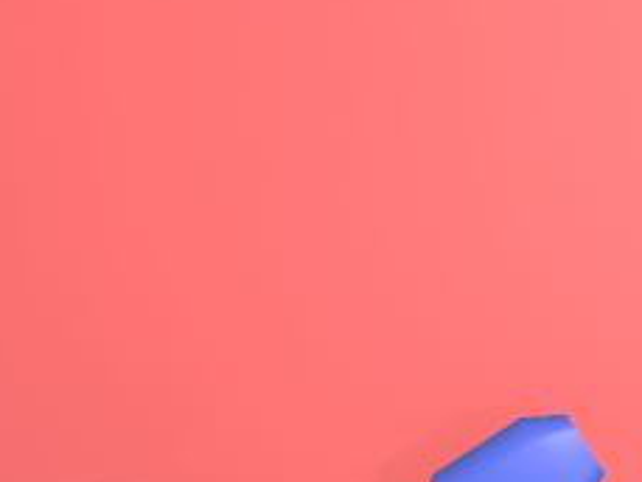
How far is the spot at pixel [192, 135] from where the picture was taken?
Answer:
Its depth is about 14.1 cm.
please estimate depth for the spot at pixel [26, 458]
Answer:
Roughly 14 cm.
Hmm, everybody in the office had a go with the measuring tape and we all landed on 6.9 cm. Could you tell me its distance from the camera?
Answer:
6.9 cm from the camera.
